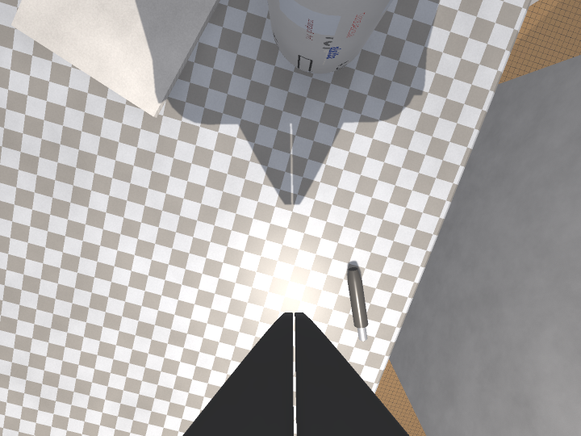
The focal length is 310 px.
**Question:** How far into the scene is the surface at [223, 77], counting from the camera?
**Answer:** 6.8 inches, roughly.

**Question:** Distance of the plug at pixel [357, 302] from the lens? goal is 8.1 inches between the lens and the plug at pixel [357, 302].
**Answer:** The camera is 7.5 inches from the plug at pixel [357, 302].

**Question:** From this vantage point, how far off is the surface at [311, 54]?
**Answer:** It's roughly 5.5 inches from the lens.

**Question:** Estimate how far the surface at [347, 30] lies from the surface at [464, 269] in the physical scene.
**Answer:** That's roughly 24.9 inches.

